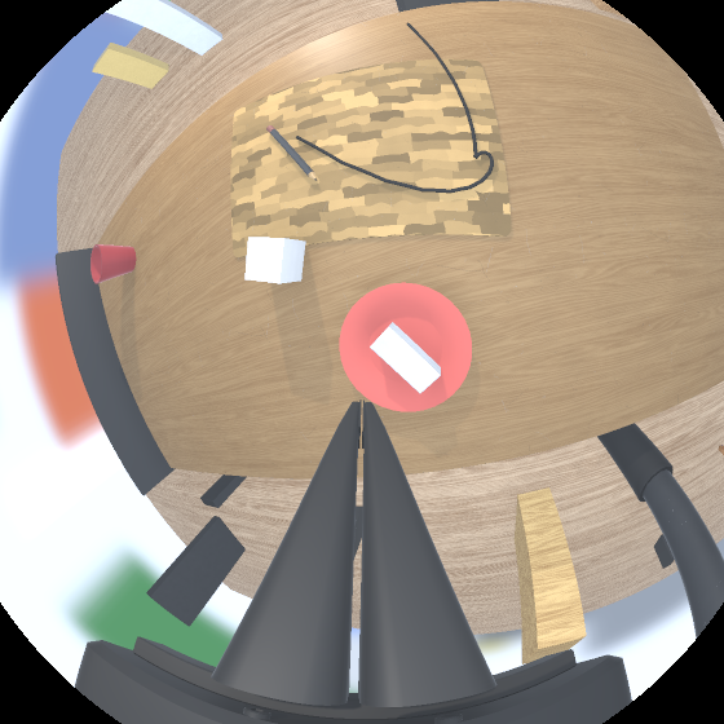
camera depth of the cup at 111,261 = 33.6 cm
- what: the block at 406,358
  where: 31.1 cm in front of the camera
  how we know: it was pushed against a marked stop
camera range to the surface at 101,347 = 52.6 cm
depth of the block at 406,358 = 31.1 cm
